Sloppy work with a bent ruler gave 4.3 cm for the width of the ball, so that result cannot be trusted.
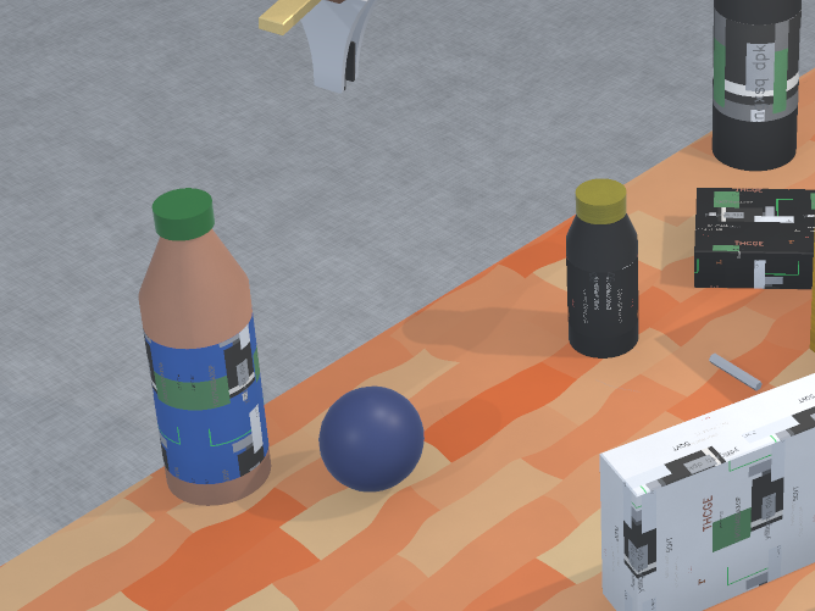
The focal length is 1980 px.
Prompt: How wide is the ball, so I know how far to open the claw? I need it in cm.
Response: 5.5 cm

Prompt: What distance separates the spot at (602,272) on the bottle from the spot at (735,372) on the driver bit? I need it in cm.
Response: 9.9 cm

